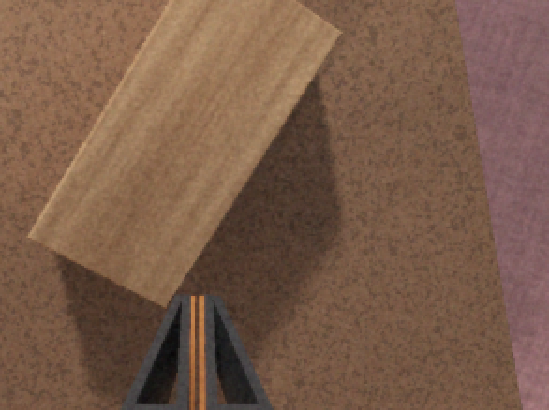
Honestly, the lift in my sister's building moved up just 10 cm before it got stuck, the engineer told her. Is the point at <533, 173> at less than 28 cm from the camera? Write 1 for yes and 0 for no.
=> 1
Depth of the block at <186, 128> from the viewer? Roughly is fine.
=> The depth is 10 cm.
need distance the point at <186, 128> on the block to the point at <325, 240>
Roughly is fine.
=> The distance is about 5 cm.
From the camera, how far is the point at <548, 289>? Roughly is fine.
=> The point at <548, 289> sits about 21 cm away.
